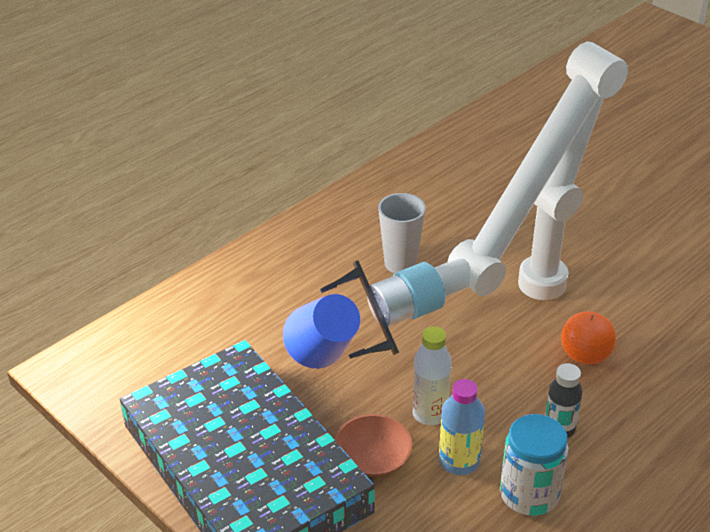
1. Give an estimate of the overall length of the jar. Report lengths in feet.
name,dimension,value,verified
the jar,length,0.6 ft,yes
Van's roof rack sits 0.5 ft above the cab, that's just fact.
0.6
